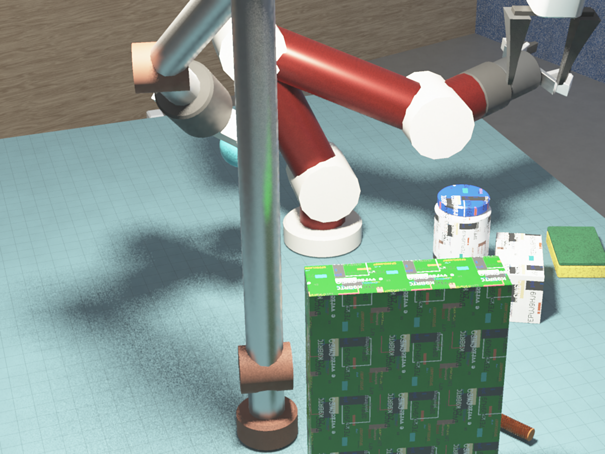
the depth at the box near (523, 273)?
148.8cm

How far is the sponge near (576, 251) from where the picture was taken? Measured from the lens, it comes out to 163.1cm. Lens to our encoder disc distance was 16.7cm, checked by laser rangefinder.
163.1cm

